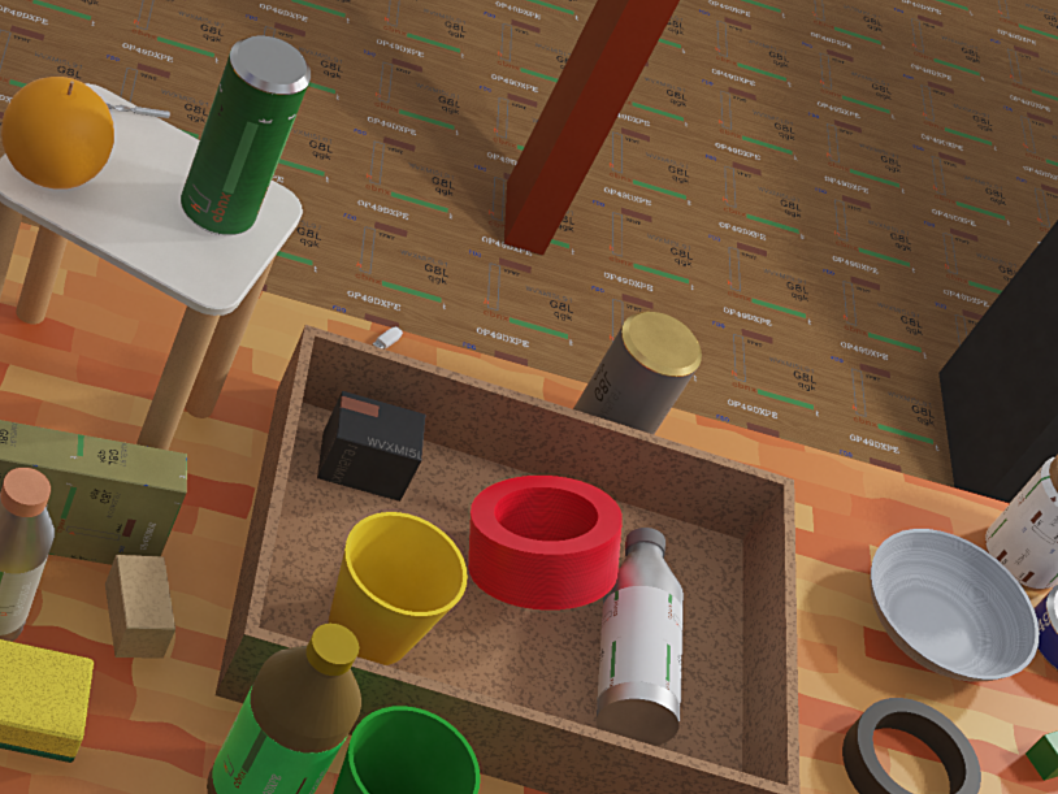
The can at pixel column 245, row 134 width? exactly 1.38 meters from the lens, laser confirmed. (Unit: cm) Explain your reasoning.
Depth ~ 138.0 cm, as given
Opposite edges: (206, 122), (282, 149)
Span in the image = sqrt((282 - 206)**2 + (149 - 122)**2) = 81 px
Focal length ~ 2160 px
Physical span = depth * span in the image / focal length = 138.0 * 81 / 2160 = 5.2 cm
